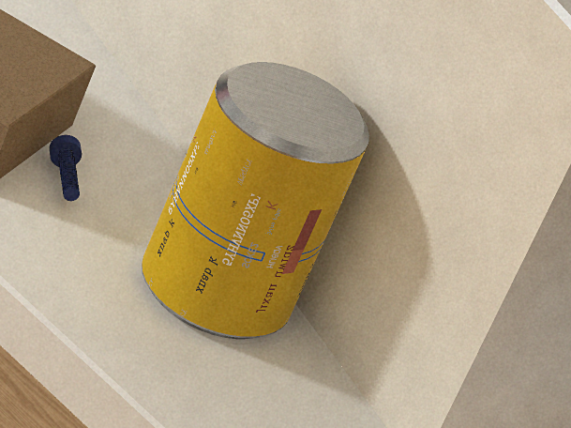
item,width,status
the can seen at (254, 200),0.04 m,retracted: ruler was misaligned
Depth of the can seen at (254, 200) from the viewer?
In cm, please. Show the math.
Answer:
Real size ≈ 7.2 cm
Opposite edges: (181, 168), (326, 234)
Size in the image = √((326 - 181)² + (234 - 168)²) = 159 px
Focal length ≈ 2970 px
Distance = focal length · real size / size in the image = 2970 · 7.2 / 159 = 134.5 cm
